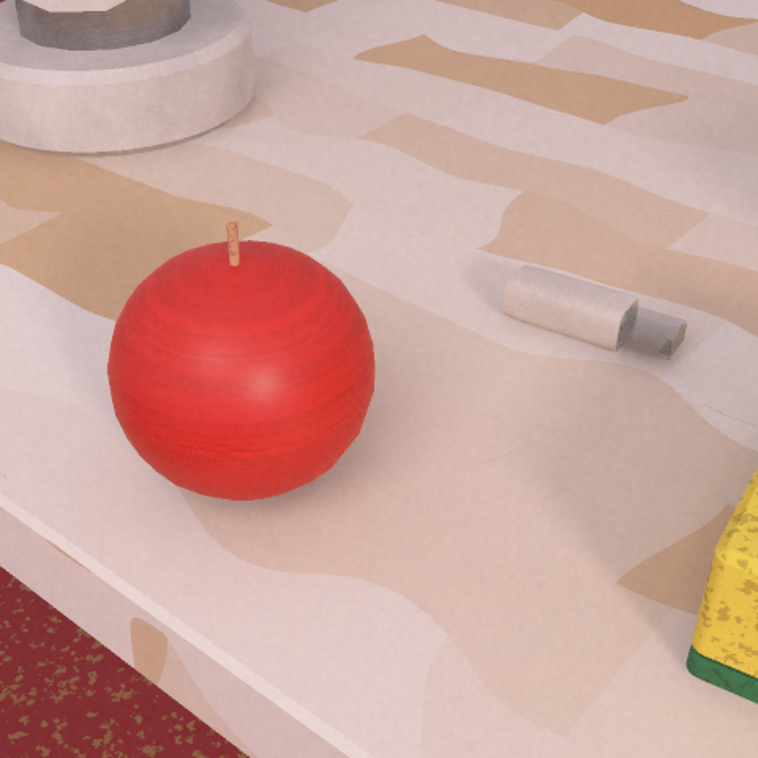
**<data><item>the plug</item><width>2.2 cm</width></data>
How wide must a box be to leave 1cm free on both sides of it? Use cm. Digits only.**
4.2

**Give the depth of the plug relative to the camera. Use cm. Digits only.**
42.4

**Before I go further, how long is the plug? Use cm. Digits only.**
6.7

